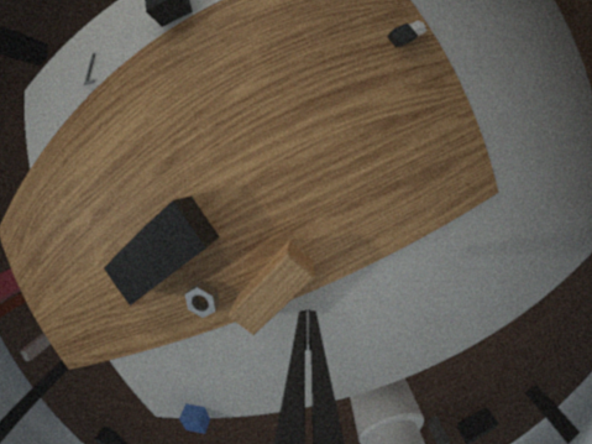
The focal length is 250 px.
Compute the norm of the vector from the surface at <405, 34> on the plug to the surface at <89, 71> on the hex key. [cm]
30.6

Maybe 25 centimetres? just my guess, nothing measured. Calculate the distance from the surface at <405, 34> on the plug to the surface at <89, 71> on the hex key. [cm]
30.6

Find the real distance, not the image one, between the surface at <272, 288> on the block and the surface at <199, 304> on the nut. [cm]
8.4

